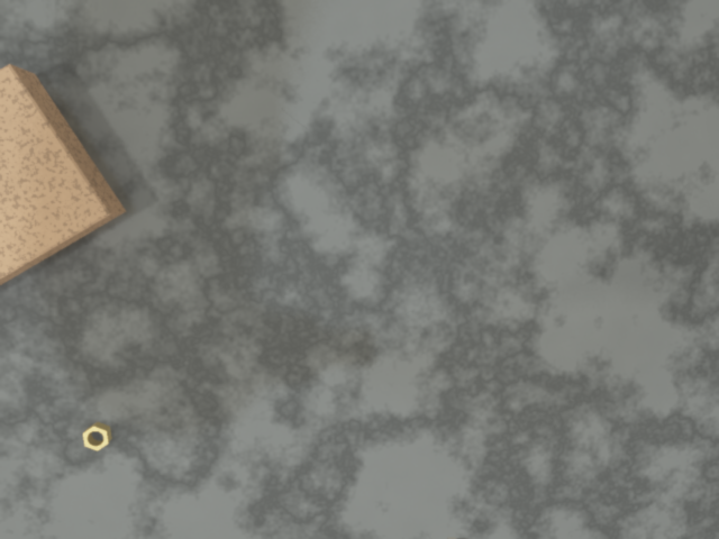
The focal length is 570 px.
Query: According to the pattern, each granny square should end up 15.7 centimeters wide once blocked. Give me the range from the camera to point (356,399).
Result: 25.7 centimeters
